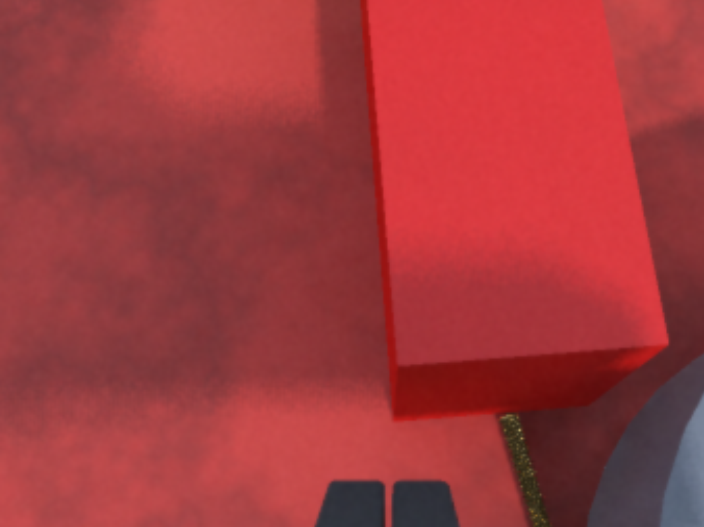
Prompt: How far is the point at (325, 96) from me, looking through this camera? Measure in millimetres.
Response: It's roughly 196 mm from the lens.

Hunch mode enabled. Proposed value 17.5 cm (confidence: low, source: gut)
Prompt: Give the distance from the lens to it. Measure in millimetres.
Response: Somewhere near 196 mm.

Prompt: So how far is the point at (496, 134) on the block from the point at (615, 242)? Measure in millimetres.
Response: That's roughly 23 mm.

